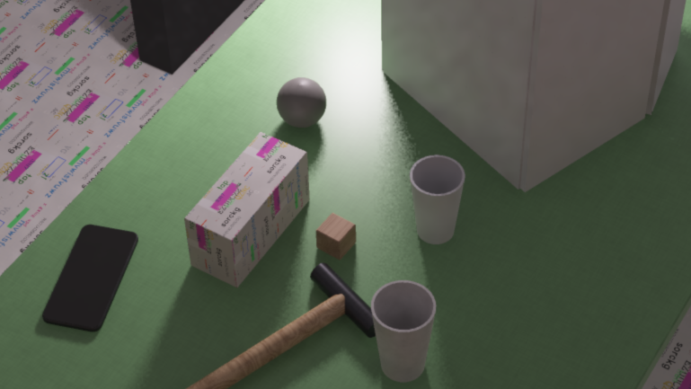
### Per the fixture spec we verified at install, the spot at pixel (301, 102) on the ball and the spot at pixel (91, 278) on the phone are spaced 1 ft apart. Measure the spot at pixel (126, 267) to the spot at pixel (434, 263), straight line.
It comes to 1.1 ft.

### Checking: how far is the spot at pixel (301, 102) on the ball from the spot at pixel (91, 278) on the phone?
I get 1 ft.

